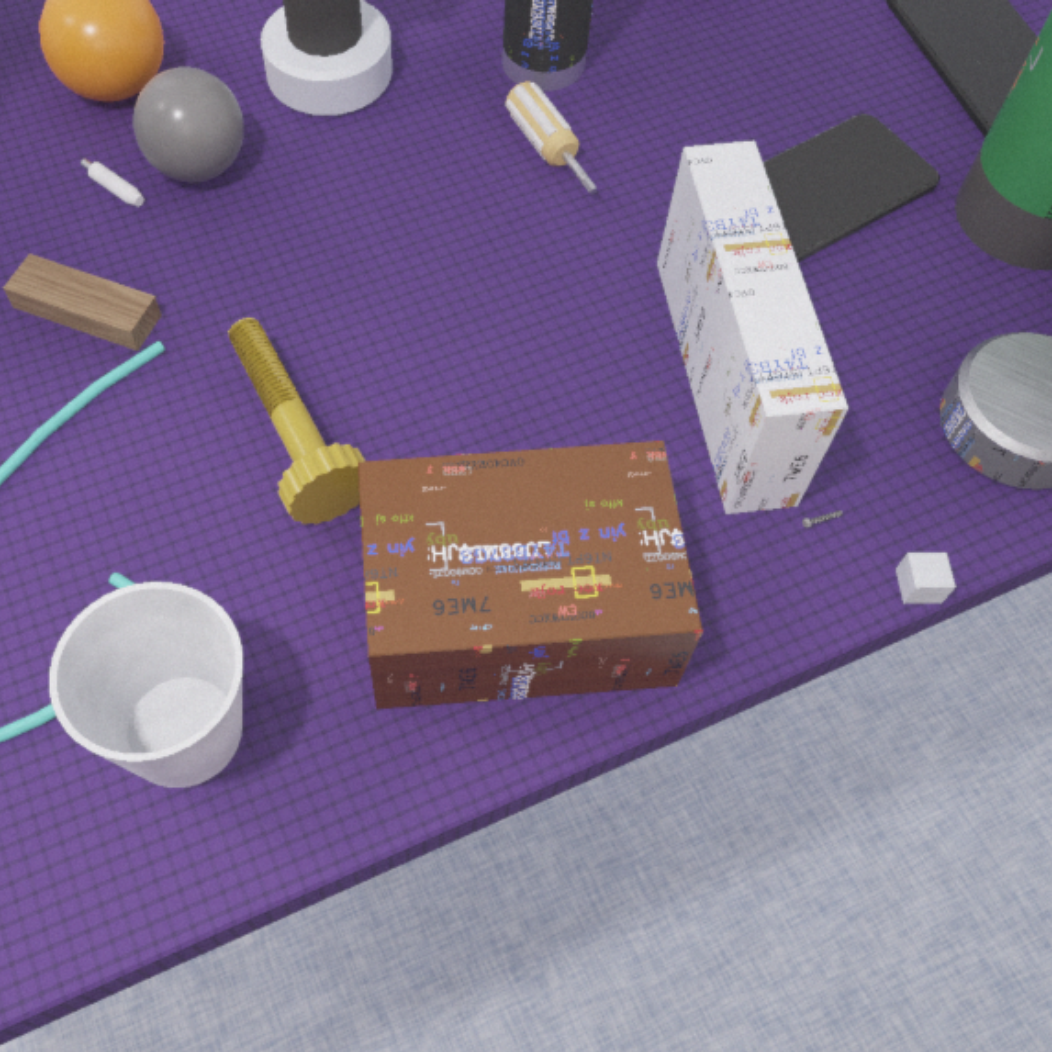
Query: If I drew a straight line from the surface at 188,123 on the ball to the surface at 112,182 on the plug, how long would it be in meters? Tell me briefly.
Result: Somewhere around 0.072 metres.
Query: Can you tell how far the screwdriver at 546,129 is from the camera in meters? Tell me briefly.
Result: It's 0.728 metres away.
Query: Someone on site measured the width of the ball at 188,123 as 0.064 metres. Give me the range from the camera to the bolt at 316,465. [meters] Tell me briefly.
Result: That's 0.585 metres.
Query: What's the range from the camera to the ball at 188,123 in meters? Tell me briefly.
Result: 0.689 metres.
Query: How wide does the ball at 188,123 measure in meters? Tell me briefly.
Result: It's 0.064 metres, as stated.
